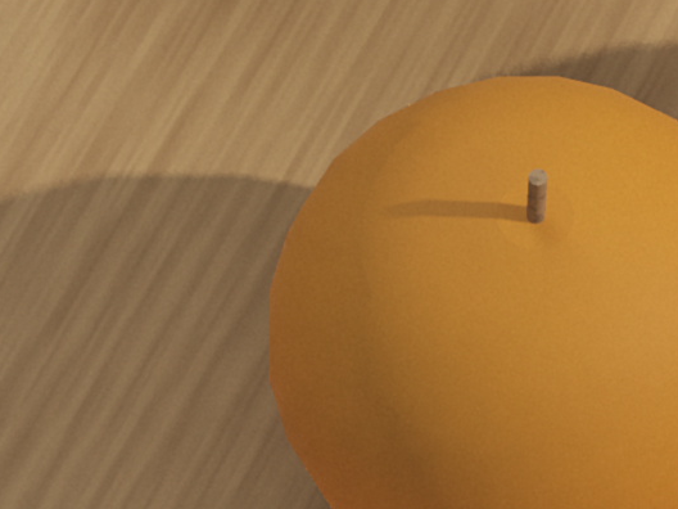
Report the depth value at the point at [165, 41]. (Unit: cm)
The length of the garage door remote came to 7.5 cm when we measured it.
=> 92.3
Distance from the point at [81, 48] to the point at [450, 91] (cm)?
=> 8.6
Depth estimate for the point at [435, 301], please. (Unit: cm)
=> 83
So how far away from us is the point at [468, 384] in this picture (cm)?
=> 82.7
